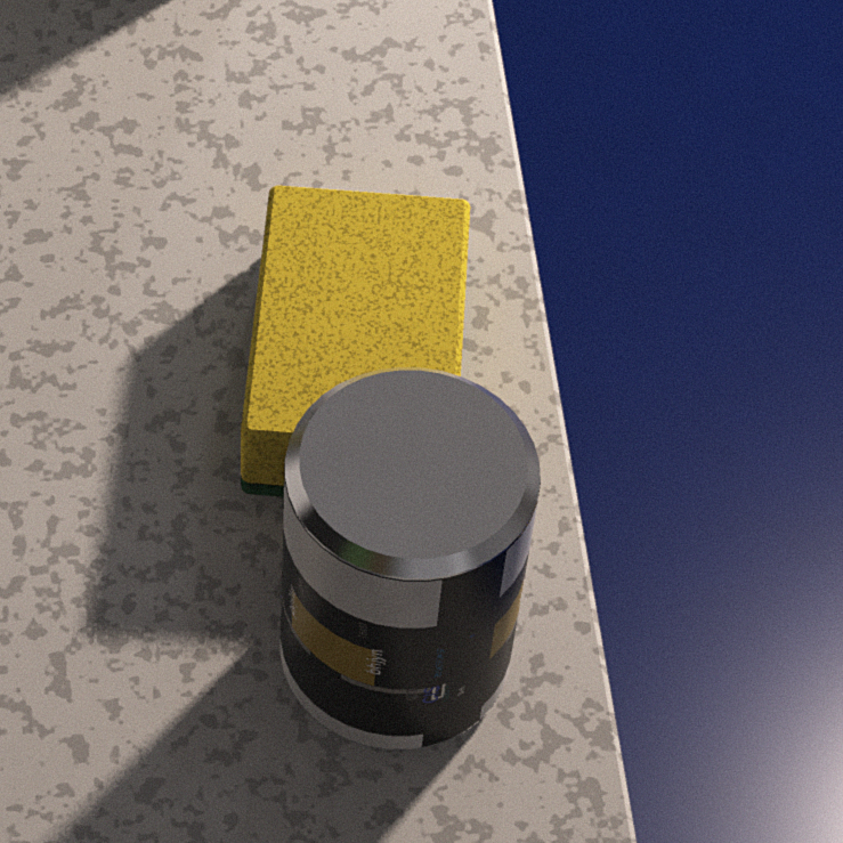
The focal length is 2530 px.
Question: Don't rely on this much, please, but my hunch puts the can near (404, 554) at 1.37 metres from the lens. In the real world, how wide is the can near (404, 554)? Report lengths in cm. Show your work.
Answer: Depth: about 74.2 cm
Edges: (283, 555), (526, 562)
Size in the image = sqrt((526 - 283)^2 + (562 - 555)^2) = 243 px
True size = depth * size in the image / focal length = 74.2 * 243 / 2530 = 7.1 cm
